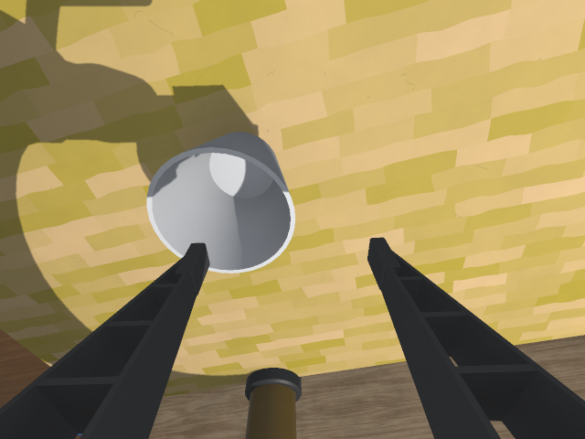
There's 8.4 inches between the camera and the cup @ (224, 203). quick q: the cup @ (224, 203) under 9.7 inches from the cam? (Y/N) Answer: Y
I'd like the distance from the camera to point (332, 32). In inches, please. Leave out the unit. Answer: 6.6
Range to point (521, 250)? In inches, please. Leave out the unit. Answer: 10.4
